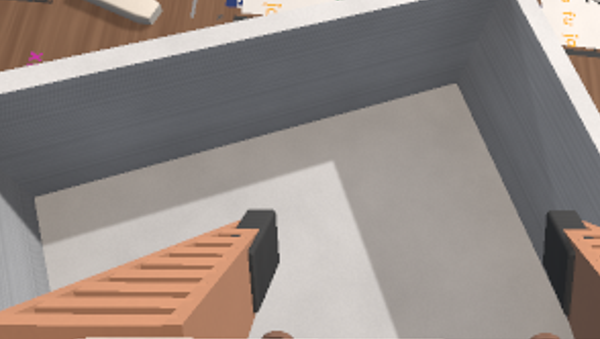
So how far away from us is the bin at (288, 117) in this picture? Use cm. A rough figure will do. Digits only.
26
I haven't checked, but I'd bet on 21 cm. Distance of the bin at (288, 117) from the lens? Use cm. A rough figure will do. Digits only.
26
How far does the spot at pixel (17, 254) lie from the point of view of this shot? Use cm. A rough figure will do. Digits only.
22
